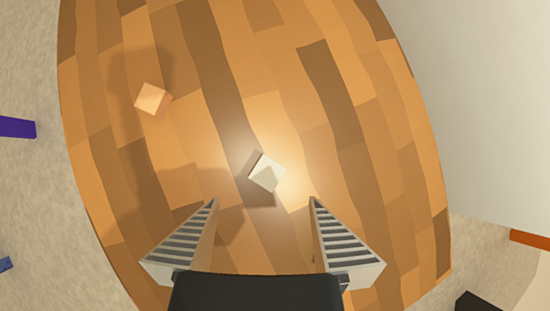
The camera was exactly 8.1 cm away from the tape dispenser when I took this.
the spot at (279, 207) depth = 28.4 cm
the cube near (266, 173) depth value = 25 cm
